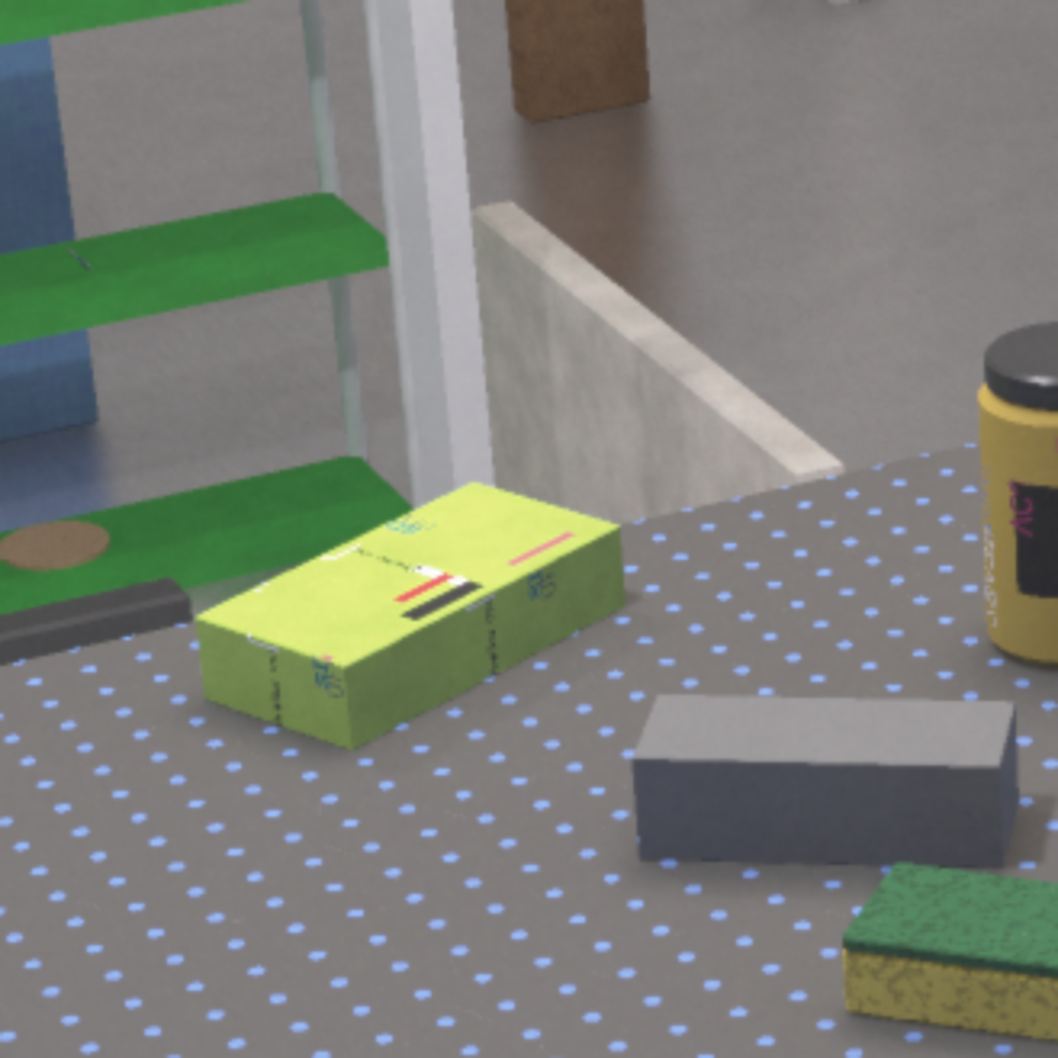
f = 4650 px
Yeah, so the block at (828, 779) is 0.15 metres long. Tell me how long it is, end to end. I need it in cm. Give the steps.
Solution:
Actual span = 15.0 cm, as given
Answer: 15.0 cm
